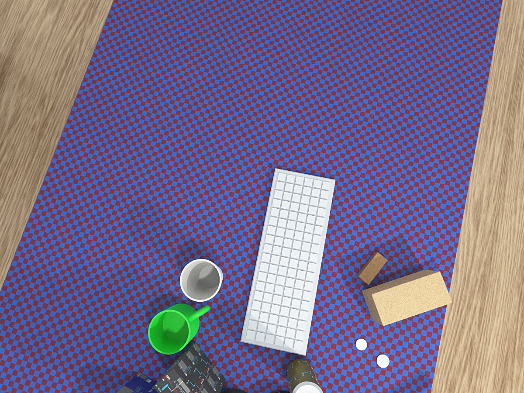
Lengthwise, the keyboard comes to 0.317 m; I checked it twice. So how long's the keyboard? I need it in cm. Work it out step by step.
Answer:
Actual span = 31.7 cm, as given
No estimate is needed, so the answer is 31.7 cm.
